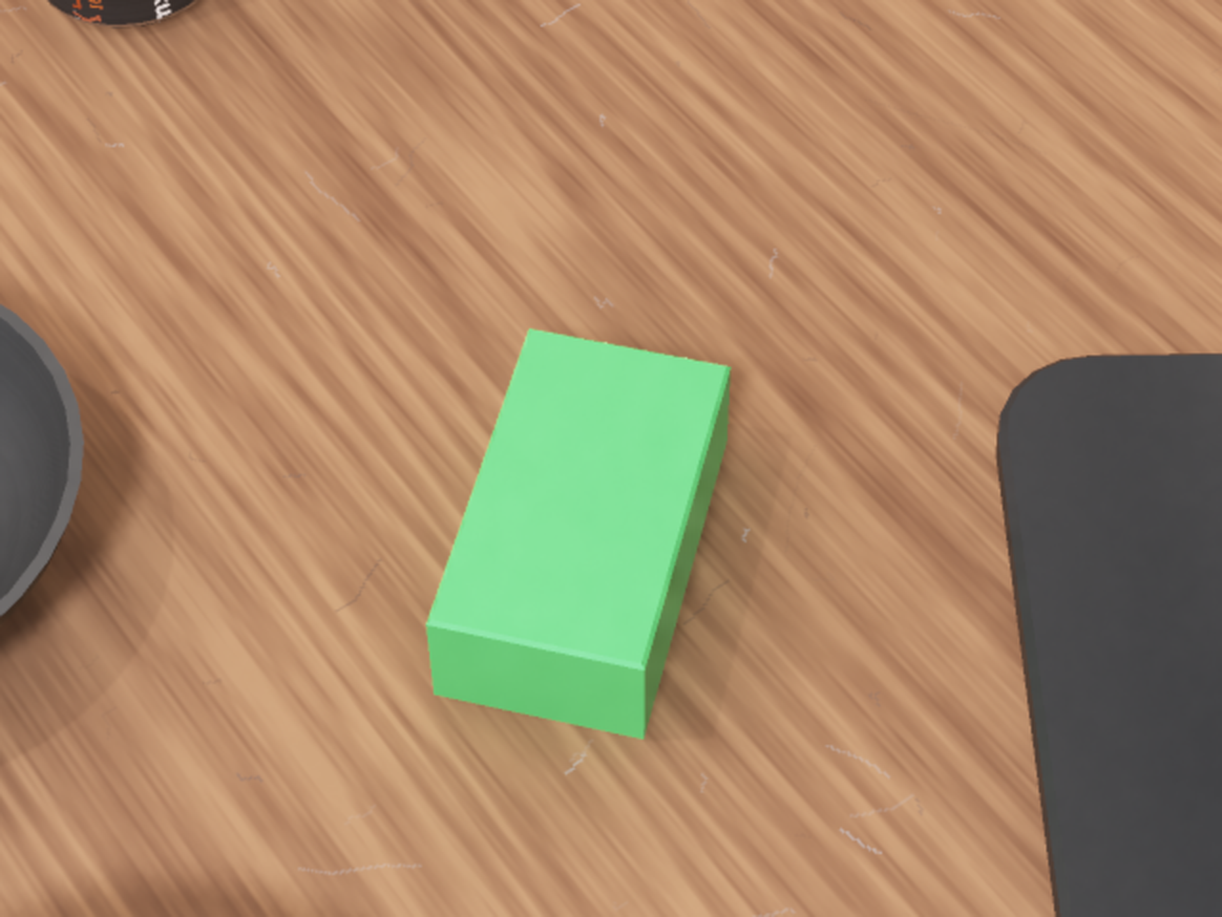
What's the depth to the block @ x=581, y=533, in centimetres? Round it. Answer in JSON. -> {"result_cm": 57}
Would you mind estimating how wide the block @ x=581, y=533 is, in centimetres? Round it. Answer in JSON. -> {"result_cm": 5}
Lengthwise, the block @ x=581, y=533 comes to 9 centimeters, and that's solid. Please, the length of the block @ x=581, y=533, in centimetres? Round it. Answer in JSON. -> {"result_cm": 9}
